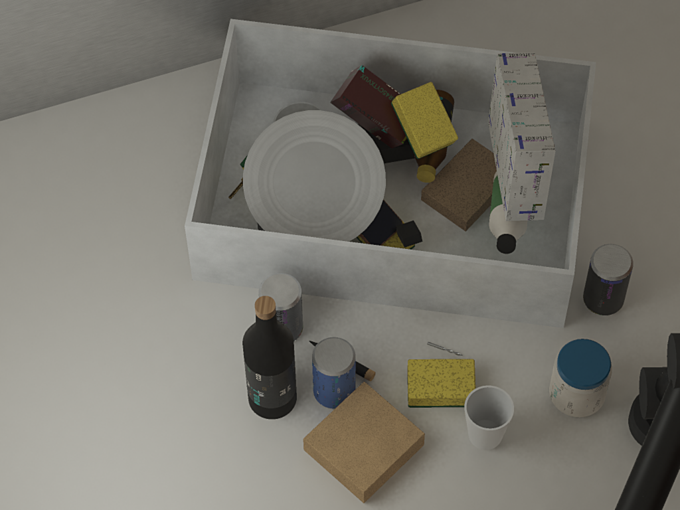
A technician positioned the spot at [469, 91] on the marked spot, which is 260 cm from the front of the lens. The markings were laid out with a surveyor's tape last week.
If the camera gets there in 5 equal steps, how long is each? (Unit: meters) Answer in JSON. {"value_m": 0.52}
